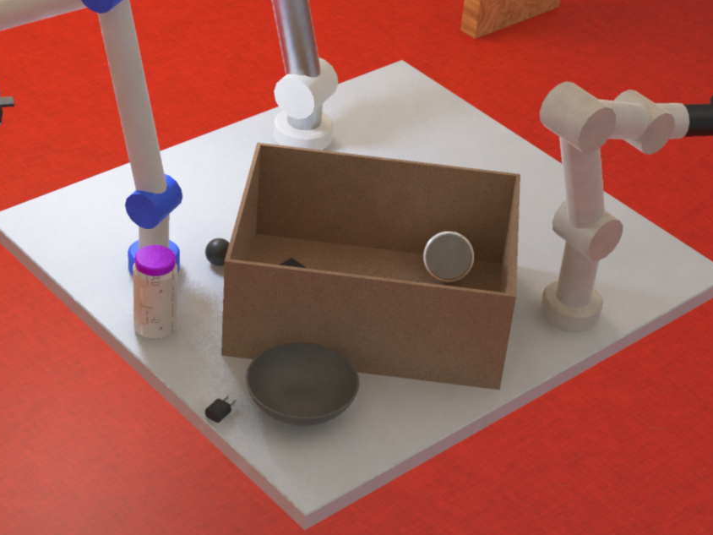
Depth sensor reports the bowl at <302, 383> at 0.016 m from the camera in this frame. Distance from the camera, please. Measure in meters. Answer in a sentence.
About 2.28 m, going by the photo. Is 0.016 m a typo?
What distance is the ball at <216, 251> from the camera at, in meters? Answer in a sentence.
I'd say 2.46 m.
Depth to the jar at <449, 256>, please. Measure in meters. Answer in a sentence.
The camera is 2.36 m from the jar at <449, 256>.
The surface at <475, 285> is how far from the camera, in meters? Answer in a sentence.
The camera is 2.49 m from the surface at <475, 285>.
